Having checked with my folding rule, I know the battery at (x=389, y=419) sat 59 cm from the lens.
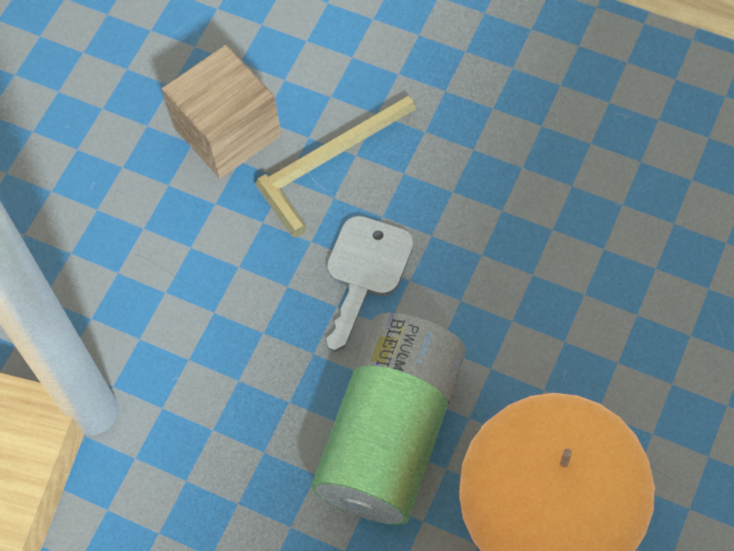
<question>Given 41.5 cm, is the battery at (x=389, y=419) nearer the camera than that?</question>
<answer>No.</answer>
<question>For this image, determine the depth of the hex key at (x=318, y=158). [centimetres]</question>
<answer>69</answer>
